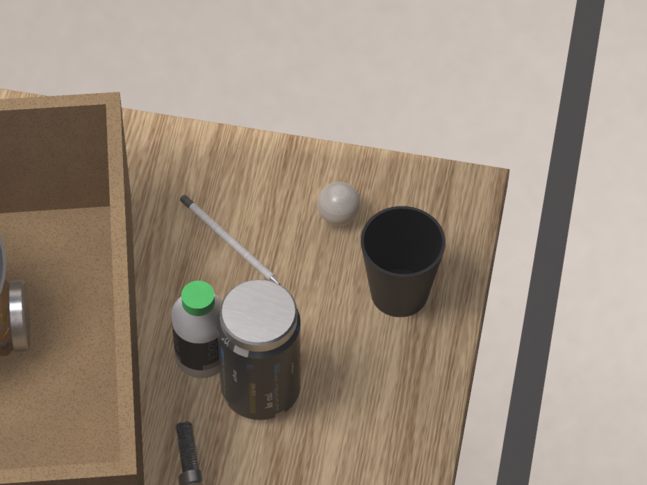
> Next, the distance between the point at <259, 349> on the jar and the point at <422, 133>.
4.6 feet
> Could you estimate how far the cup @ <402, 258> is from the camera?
7.3 feet
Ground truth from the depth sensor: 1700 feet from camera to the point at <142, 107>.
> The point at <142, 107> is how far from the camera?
Roughly 11.3 feet. The 1700 feet figure must have the wrong number or unit.
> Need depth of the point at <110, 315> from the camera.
7.2 feet
